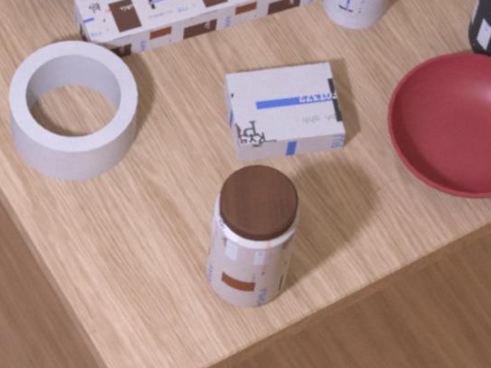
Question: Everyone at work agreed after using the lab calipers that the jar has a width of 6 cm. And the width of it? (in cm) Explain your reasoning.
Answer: Physical span = 6.0 cm (your figure)
No estimate is needed, so the answer is 6.0 cm.
